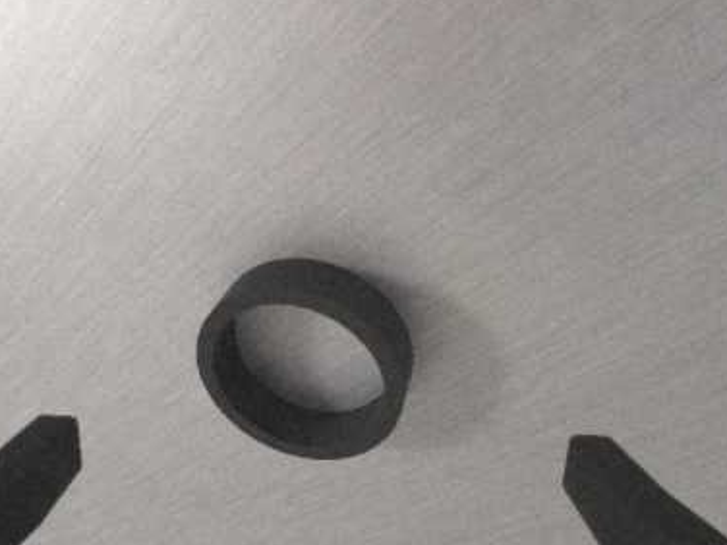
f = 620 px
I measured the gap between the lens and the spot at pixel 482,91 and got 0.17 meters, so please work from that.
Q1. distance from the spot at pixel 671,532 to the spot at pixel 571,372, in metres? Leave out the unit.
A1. 0.127

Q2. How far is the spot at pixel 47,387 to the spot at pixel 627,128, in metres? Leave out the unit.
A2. 0.254

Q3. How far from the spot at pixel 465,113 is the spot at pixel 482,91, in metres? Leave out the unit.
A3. 0.007

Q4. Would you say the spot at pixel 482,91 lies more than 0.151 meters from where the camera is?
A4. Yep.

